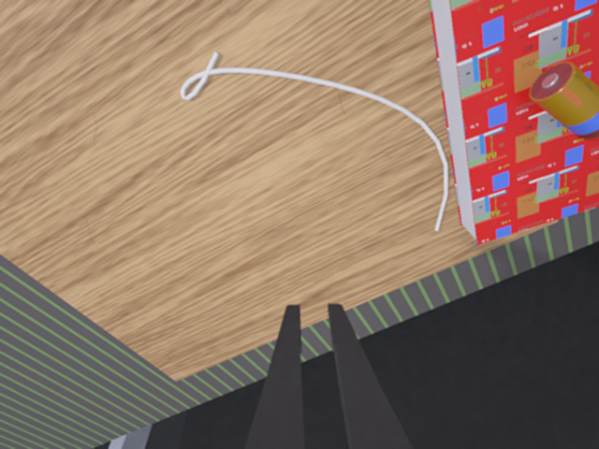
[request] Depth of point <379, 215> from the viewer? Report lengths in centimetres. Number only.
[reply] 30.2
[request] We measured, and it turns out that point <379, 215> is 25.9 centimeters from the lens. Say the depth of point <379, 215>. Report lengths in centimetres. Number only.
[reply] 25.9
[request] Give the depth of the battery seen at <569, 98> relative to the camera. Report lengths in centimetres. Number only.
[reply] 16.8
